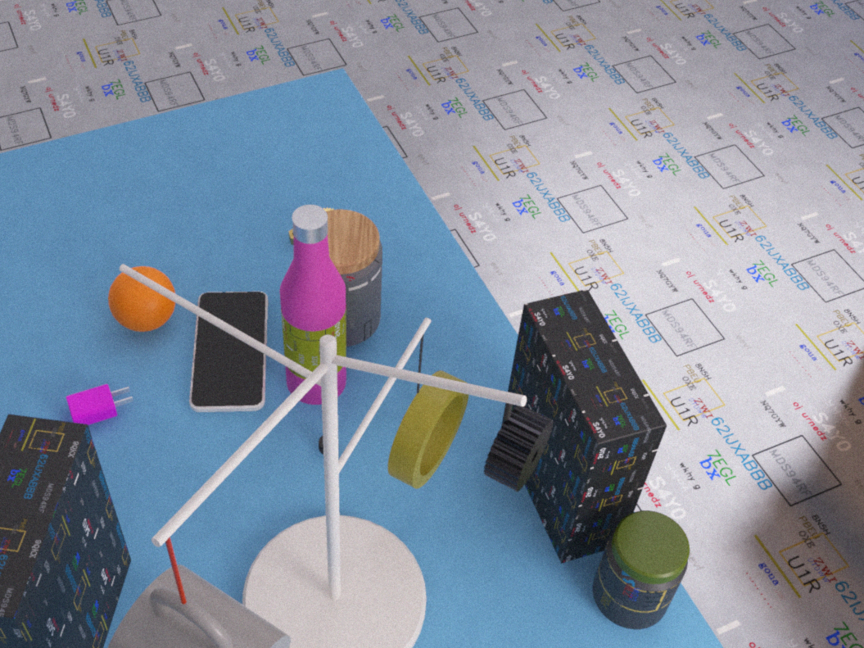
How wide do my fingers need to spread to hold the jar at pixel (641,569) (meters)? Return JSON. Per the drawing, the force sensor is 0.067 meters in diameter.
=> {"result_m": 0.063}
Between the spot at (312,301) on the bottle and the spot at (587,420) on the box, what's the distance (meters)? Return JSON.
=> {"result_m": 0.272}
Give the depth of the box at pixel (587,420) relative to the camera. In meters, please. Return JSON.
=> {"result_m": 0.854}
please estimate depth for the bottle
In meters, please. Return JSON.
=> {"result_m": 0.98}
